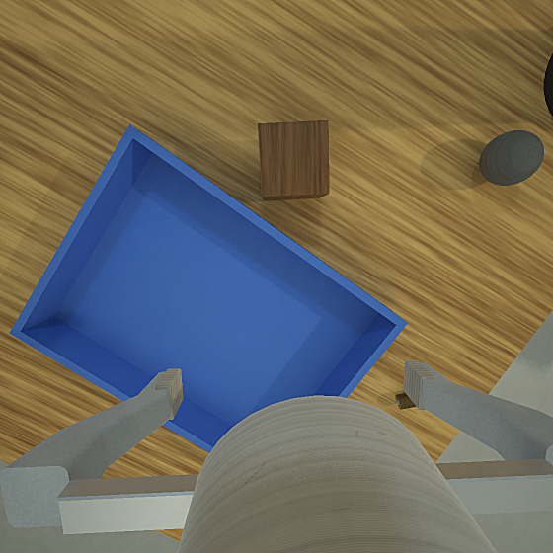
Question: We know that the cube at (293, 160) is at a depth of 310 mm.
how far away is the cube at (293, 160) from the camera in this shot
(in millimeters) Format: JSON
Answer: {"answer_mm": 310}

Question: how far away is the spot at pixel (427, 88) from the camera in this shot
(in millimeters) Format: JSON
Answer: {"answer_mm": 363}

